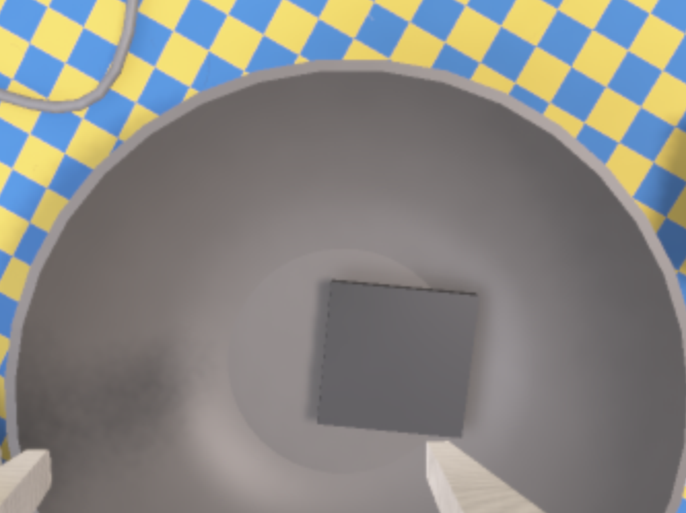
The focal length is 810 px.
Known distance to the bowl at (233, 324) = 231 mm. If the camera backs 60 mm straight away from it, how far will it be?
291 mm
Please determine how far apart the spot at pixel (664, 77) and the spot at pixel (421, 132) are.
77 mm
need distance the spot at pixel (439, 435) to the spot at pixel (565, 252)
63 mm
